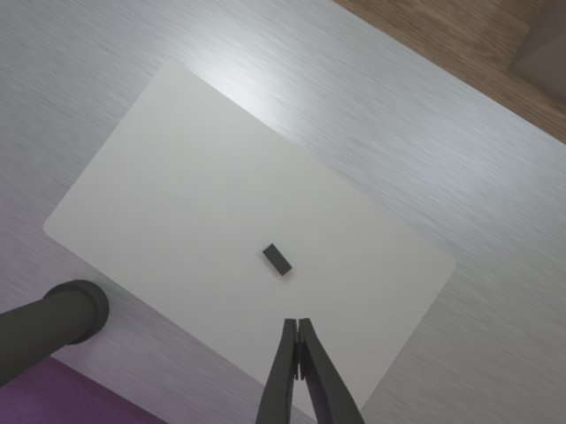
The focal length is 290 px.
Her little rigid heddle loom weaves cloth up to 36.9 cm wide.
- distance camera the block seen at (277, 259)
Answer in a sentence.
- The distance between the lens and the block seen at (277, 259) is 43.3 cm.
